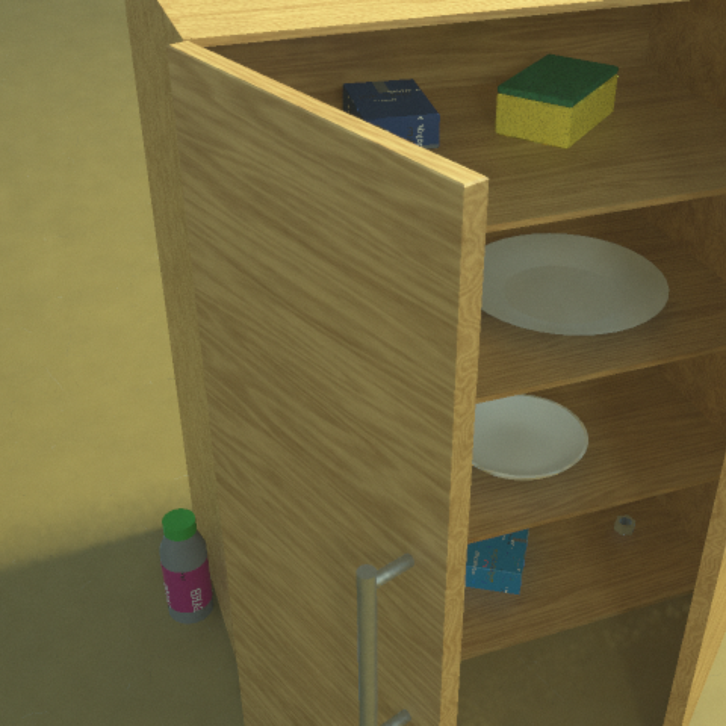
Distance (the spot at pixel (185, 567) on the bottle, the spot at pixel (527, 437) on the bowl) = 13.4 in
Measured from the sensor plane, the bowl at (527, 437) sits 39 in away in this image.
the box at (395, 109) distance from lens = 32.5 in
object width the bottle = 1.6 in
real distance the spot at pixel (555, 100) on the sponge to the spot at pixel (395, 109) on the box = 4.9 in
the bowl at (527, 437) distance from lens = 39 in
